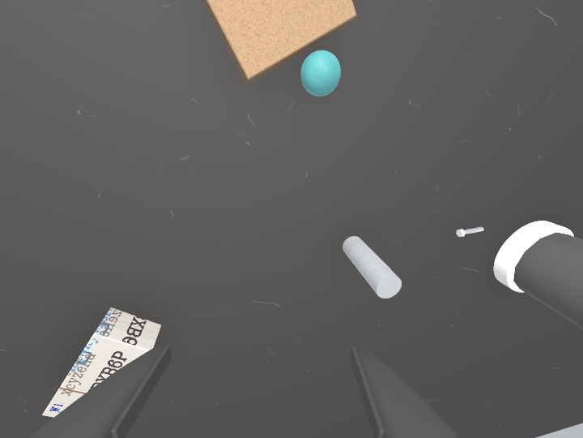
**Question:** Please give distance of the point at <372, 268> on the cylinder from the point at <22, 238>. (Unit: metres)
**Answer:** 0.272

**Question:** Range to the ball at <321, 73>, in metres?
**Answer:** 0.163

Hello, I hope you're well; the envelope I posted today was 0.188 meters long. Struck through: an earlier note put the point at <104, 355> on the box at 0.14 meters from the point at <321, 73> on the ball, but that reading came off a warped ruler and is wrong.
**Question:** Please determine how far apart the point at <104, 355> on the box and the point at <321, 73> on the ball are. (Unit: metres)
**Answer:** 0.276

